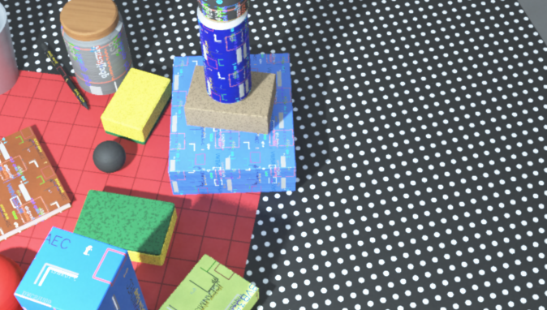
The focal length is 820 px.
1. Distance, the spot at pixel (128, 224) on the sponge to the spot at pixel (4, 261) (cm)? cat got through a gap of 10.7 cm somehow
13.9
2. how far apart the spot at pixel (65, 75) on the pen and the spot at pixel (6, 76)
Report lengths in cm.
7.4
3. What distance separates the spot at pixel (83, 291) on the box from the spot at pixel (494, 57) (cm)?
65.9
